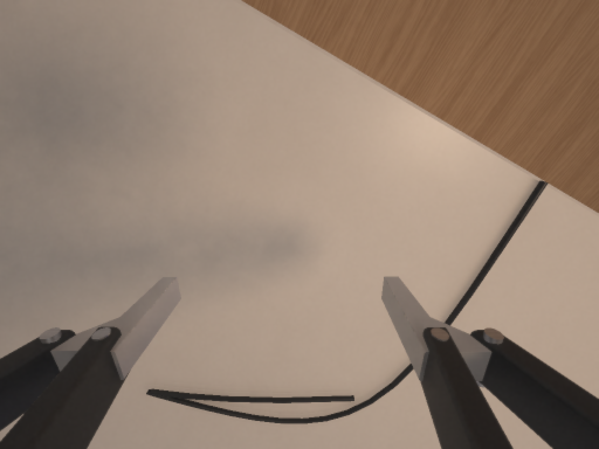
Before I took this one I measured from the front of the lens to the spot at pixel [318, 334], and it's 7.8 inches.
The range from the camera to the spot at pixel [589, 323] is 7.8 inches.
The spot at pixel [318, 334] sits 7.8 inches from the camera.
